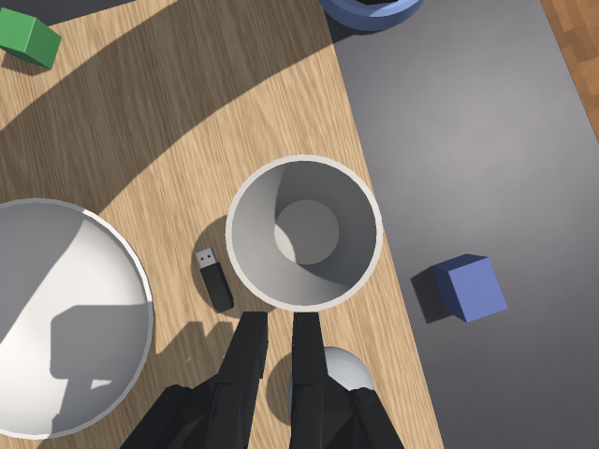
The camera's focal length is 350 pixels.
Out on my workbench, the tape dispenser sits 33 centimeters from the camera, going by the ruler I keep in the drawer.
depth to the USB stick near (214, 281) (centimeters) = 25.2
